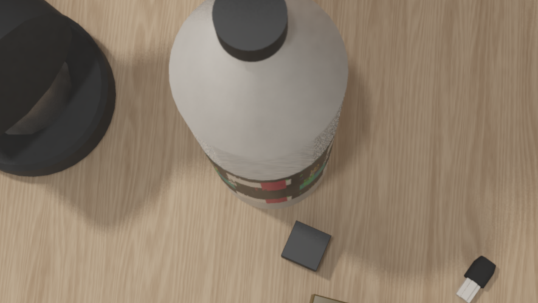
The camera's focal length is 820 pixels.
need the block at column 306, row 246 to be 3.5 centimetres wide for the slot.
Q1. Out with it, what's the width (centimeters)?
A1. 2.7 cm

